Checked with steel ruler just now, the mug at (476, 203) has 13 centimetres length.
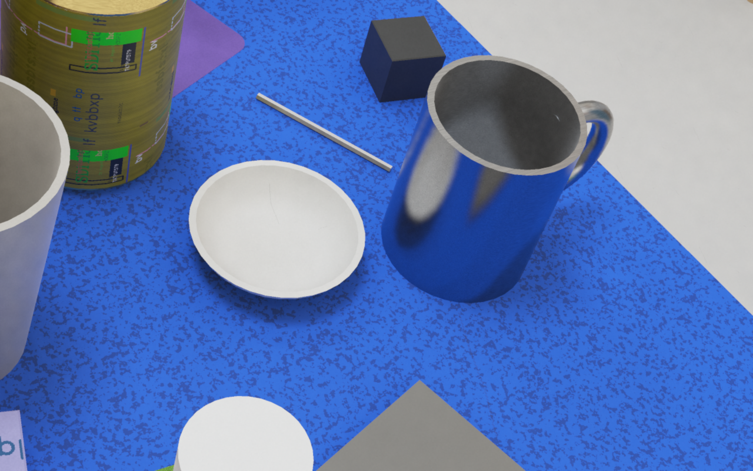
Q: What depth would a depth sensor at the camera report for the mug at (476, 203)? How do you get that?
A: Actual size = 13.0 cm (as stated)
Opposite edges: (423, 291), (542, 70)
Size in the image = sqrt((542 - 423)**2 + (291 - 70)**2) = 251 px
Focal length ~ 1350 px
Distance = focal length * actual size / size in the image = 1350 * 13.0 / 251 = 69.9 cm
